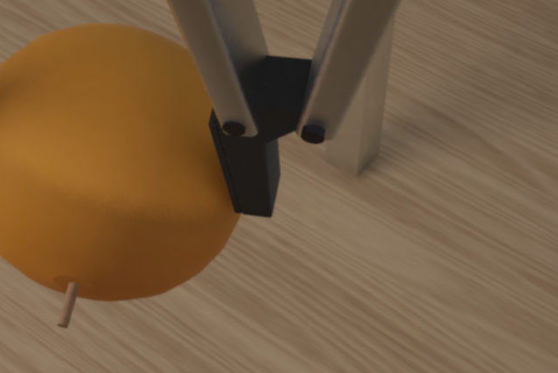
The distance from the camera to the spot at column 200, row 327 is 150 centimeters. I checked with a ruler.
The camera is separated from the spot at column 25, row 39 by 192.3 centimeters.
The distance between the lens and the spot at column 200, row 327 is 150 centimeters.
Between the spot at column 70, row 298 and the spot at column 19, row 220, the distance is 2.5 centimeters.
